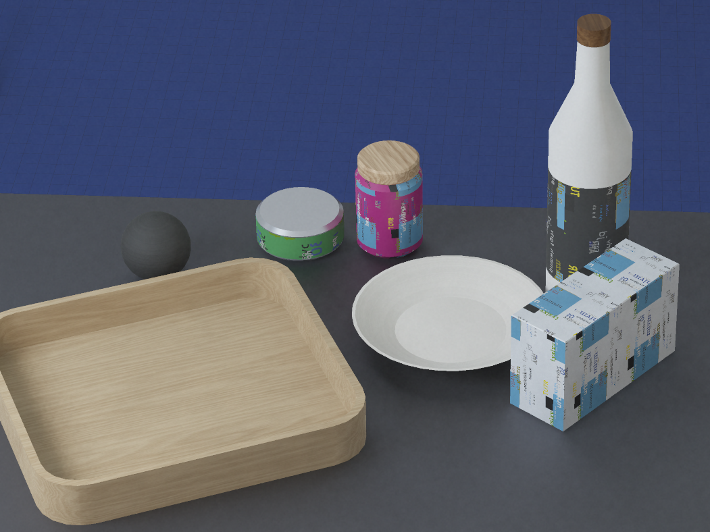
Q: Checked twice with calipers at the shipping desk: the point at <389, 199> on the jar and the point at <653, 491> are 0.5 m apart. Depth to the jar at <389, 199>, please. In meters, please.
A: 3.2 m
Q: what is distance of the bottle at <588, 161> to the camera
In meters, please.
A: 3 m
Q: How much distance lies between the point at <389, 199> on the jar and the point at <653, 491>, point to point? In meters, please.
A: 0.5 m
